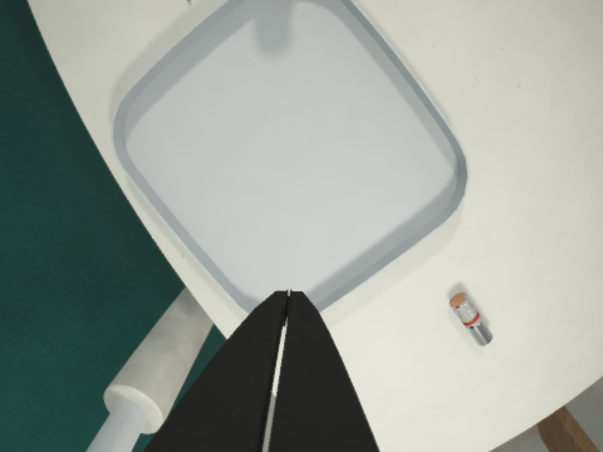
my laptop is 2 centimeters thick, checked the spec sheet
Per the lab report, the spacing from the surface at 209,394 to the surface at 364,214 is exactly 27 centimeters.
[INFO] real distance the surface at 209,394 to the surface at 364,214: 27 centimeters.
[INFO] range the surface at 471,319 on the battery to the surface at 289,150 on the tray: 25 centimeters.
